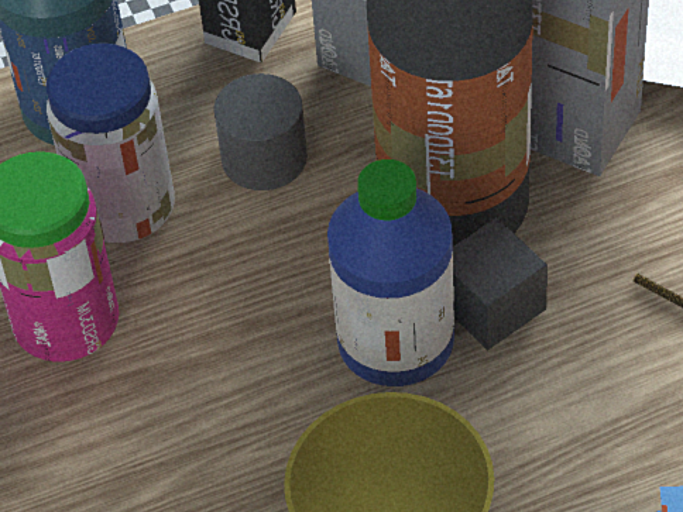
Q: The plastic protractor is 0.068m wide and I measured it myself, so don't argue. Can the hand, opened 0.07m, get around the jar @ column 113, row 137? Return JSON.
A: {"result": true}
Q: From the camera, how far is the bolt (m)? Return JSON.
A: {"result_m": 1.28}
